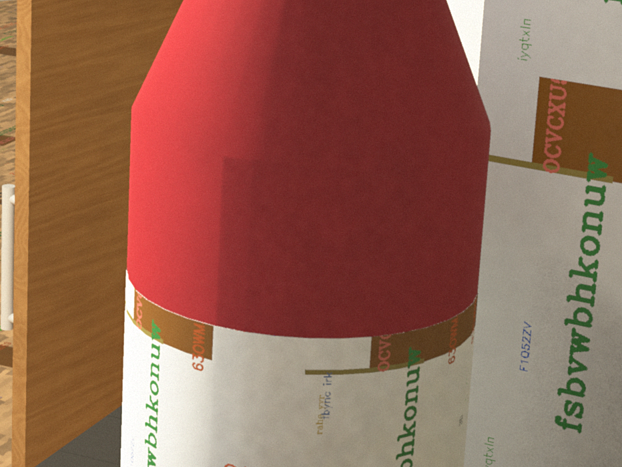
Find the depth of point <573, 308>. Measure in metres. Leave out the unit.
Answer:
0.483
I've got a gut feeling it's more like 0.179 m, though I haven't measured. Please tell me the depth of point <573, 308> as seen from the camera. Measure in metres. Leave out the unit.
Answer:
0.483
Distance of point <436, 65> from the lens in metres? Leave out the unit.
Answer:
0.424
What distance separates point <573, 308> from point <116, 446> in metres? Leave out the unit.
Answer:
0.288
